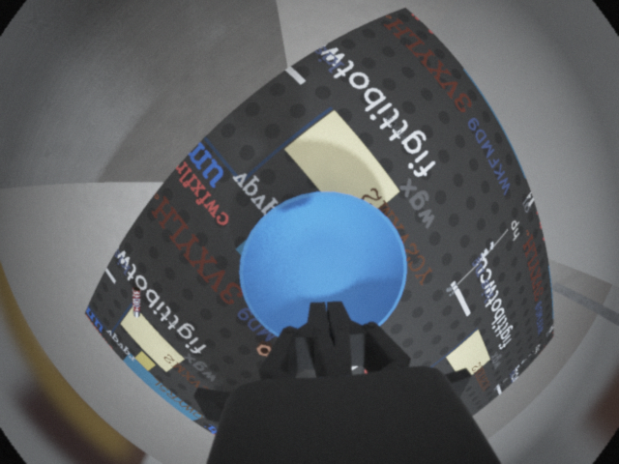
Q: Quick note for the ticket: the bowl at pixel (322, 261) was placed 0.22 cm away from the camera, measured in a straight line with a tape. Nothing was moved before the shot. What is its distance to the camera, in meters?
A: That 0.22 cm doesn't fit this picture. I'd estimate 0.22 metres.
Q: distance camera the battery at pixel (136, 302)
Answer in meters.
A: 0.224 metres.
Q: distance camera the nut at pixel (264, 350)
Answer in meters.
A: 0.241 metres.
